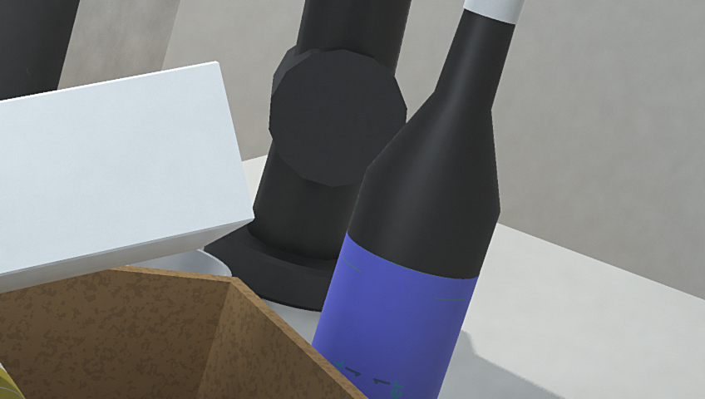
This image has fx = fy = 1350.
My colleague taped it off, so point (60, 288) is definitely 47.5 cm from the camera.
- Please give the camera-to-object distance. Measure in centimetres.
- 47.5 cm
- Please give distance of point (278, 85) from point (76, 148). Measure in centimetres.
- 44.7 cm
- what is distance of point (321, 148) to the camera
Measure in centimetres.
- 77.2 cm
